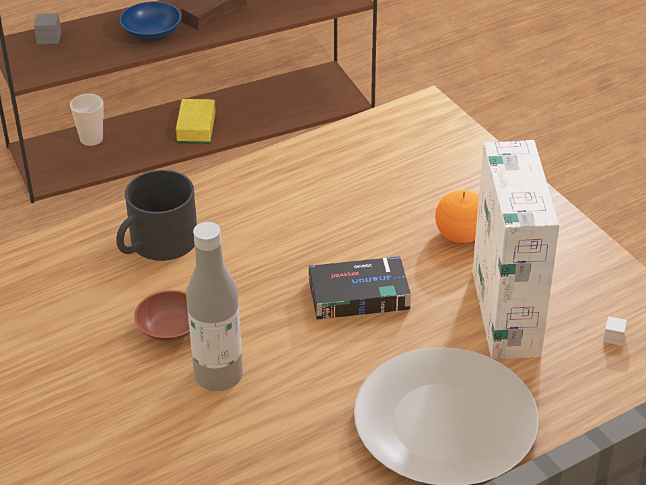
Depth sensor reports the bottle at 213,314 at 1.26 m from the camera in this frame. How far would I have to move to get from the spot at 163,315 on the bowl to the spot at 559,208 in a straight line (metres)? Straight line: 0.45 m.
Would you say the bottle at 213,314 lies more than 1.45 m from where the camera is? No
